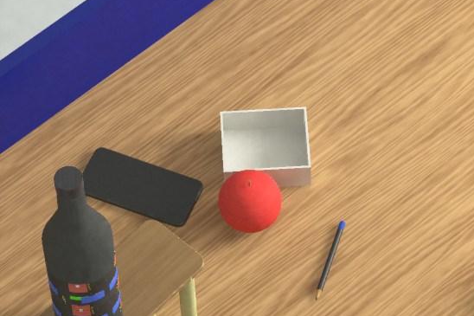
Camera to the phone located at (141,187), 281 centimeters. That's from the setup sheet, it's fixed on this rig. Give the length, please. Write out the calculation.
Depth ~ 281.0 cm (given)
Edges: (85, 168), (194, 206)
Size in pixels = sqrt((194 - 85)**2 + (206 - 168)**2) = 115 px
Focal length ~ 2540 px
Actual size = depth * size in pixels / focal length = 281.0 * 115 / 2540 = 12.7 cm
